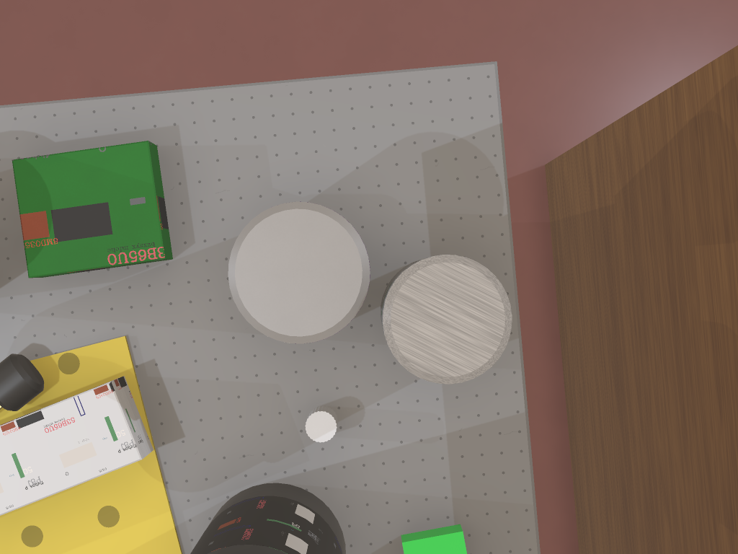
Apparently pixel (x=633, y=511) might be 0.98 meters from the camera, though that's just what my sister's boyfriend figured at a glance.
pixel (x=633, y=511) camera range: 1.21 meters
